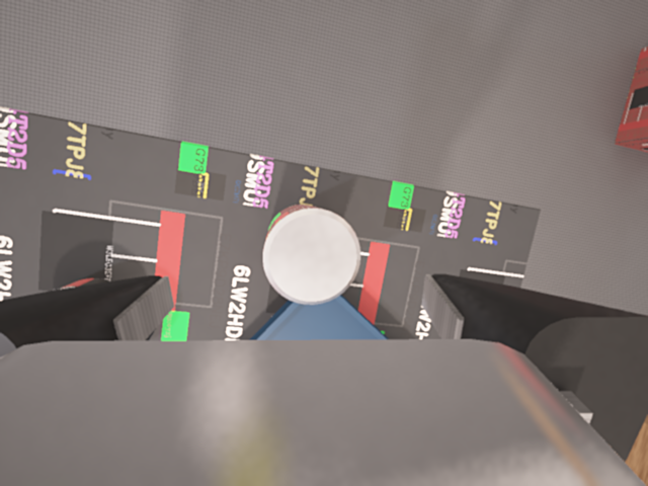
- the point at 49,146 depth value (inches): 11
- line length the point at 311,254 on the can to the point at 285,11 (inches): 48.9
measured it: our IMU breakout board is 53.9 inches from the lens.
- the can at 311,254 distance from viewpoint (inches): 8.7
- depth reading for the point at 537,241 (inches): 55.8
